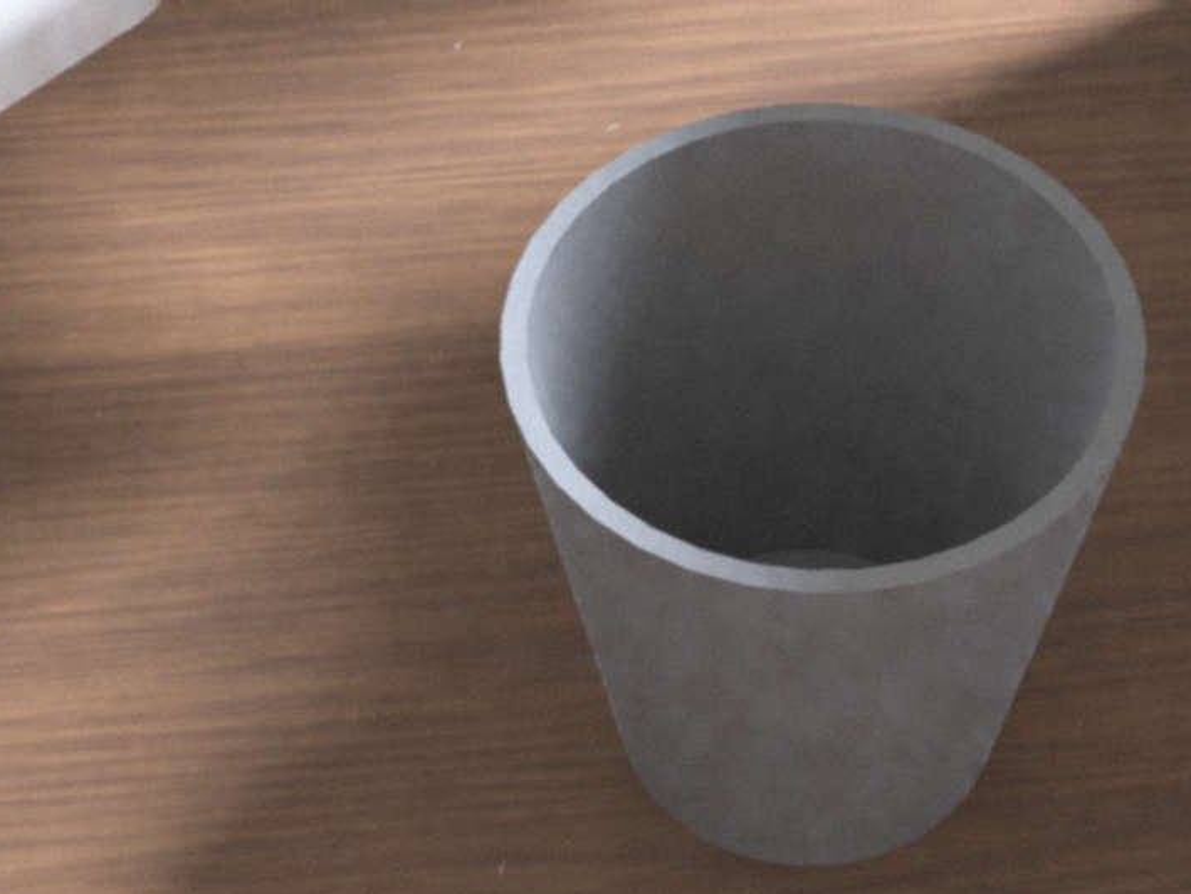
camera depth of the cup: 389 mm
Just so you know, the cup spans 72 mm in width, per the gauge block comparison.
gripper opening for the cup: 72 mm
